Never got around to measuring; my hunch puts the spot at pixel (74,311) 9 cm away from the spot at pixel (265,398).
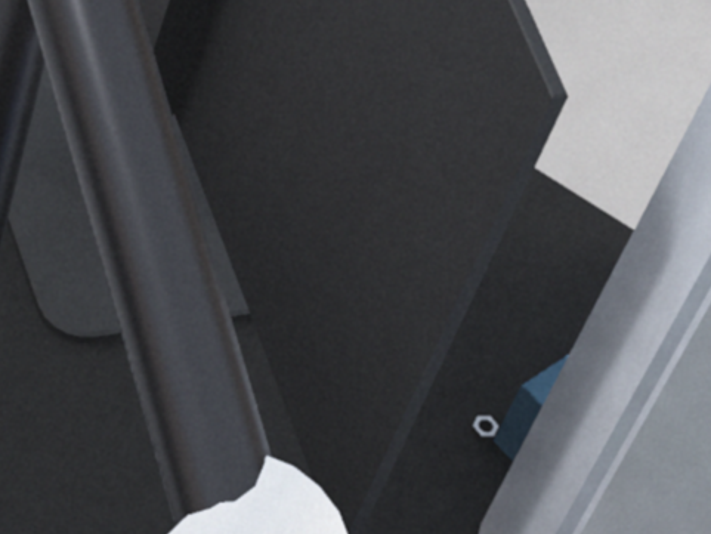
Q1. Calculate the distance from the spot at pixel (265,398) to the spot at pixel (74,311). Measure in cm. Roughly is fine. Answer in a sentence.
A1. They're about 12 cm apart.

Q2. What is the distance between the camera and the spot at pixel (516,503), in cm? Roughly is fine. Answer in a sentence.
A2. It's about 191 cm away.

